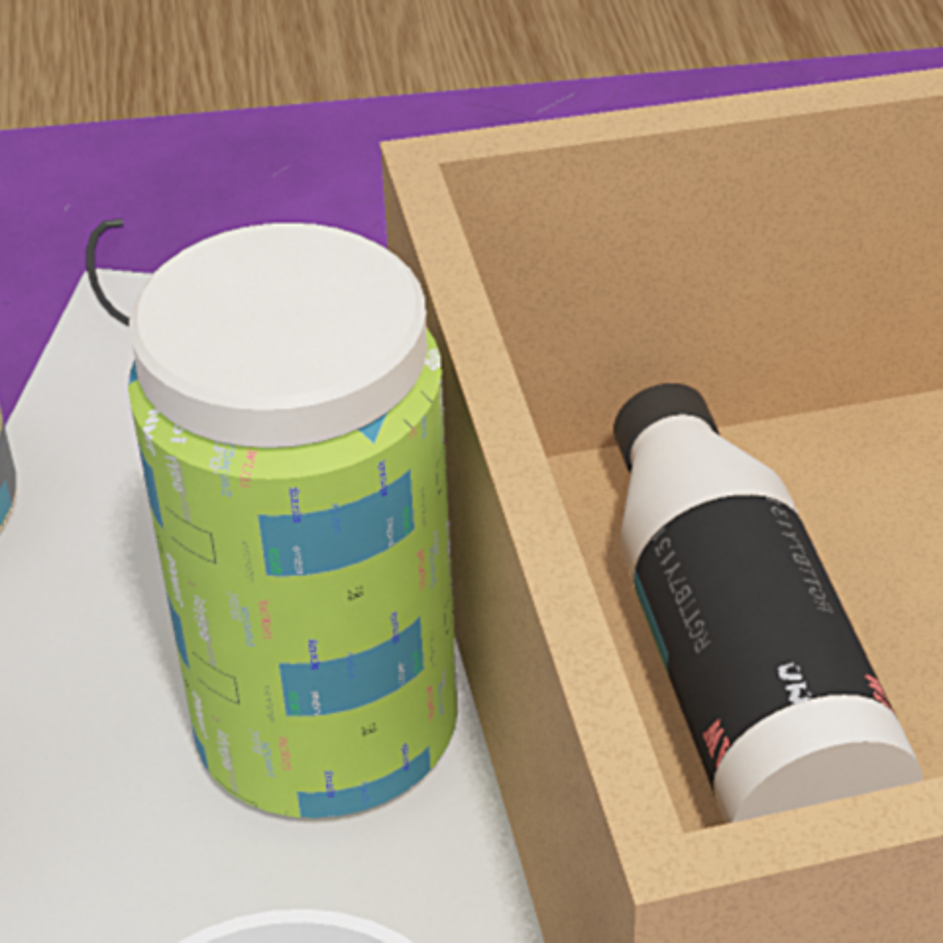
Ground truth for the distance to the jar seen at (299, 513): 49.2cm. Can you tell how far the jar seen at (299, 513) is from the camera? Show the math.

Depth ≈ 49.2 cm, as given
There's nothing to calculate: the depth is 49.2 cm.
